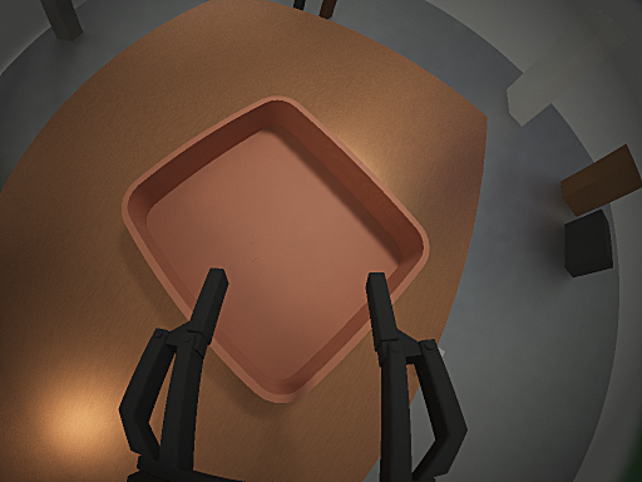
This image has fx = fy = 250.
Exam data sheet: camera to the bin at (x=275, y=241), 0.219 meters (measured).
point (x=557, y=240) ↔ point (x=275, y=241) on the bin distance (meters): 1.875
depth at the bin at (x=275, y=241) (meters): 0.219
